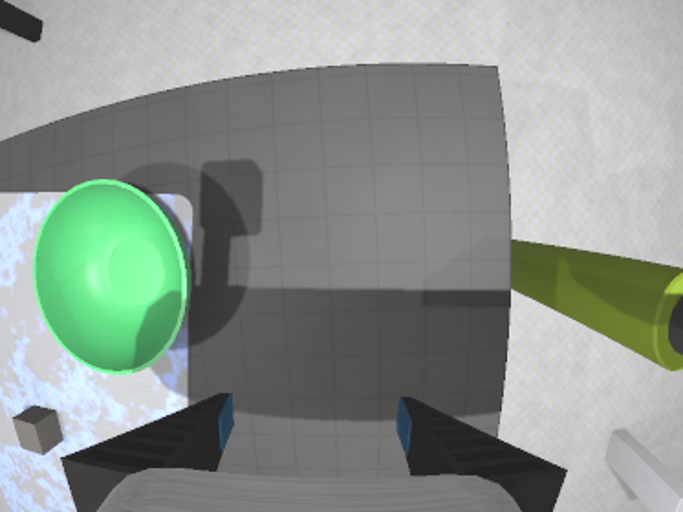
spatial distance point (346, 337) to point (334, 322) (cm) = 1.4
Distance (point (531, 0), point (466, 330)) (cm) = 129.7
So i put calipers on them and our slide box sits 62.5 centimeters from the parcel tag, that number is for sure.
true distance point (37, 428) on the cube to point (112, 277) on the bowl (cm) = 17.9
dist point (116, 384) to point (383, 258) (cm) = 25.3
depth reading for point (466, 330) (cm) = 28
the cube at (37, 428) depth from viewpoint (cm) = 27
